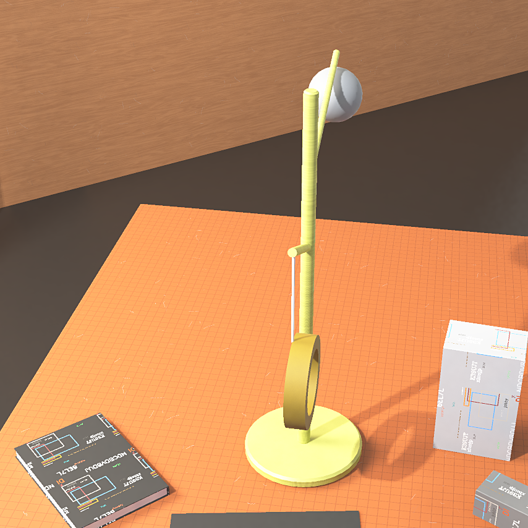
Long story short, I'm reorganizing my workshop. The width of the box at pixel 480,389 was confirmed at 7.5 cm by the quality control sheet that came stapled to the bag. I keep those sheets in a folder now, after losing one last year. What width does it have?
It's 7.5 cm.
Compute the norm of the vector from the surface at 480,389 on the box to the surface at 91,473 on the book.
I get 36.7 cm.
